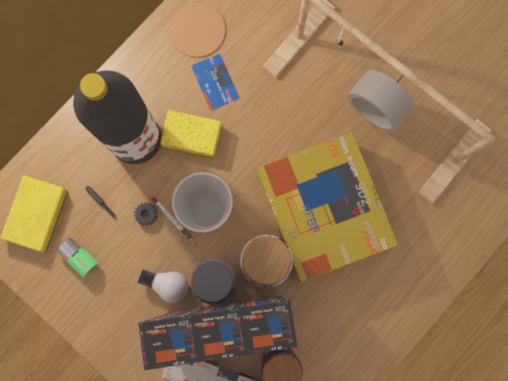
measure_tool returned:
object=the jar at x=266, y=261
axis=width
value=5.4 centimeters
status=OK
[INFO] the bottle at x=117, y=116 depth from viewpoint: 64.8 centimeters.
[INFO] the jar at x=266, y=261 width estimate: 5.4 centimeters.
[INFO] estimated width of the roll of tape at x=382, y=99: 6.5 centimeters.
